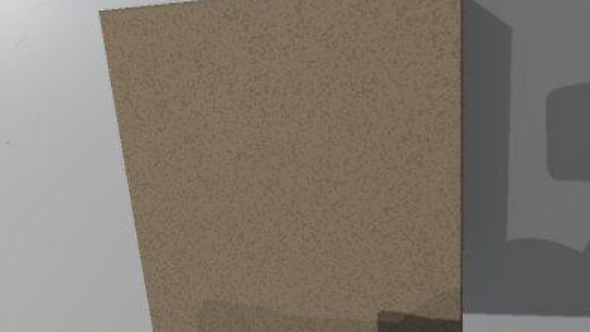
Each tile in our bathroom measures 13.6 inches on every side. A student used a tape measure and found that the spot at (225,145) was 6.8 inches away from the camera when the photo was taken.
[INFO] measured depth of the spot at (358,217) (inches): 6.7
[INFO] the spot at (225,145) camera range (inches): 6.8
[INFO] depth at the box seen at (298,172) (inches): 6.7
